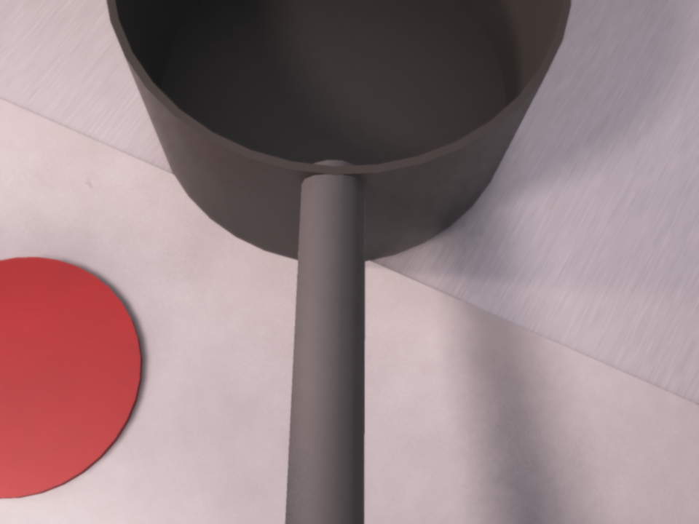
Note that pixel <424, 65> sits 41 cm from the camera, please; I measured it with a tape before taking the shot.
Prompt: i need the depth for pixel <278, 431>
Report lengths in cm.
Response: 35

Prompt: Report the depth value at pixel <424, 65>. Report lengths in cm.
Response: 41

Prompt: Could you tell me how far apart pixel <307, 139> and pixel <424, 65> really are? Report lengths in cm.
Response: 7

